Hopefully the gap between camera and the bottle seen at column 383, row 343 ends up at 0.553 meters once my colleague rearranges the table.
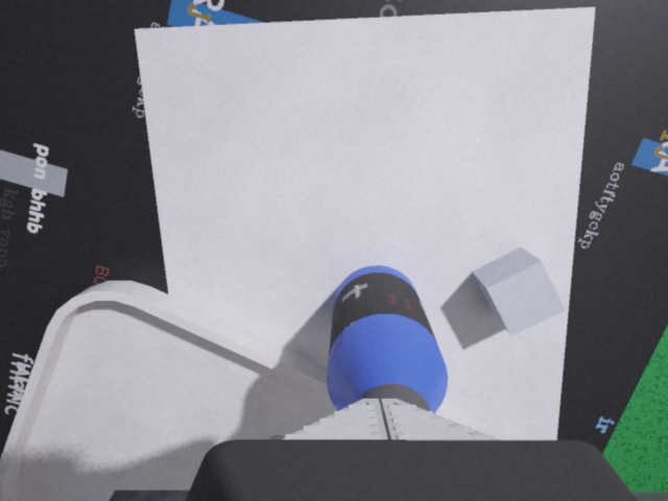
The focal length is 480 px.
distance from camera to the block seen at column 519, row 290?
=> 0.263 meters
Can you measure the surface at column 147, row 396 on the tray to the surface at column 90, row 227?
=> 0.117 meters
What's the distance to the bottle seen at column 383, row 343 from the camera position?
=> 0.199 meters
